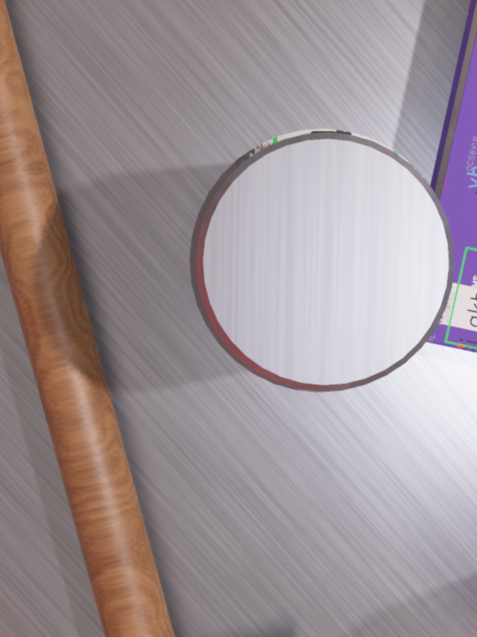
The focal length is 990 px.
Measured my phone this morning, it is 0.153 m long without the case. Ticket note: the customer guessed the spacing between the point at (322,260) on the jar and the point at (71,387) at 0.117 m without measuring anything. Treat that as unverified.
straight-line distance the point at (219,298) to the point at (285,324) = 0.019 m
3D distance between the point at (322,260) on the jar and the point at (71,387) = 0.127 m
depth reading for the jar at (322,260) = 0.263 m
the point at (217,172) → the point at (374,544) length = 0.153 m
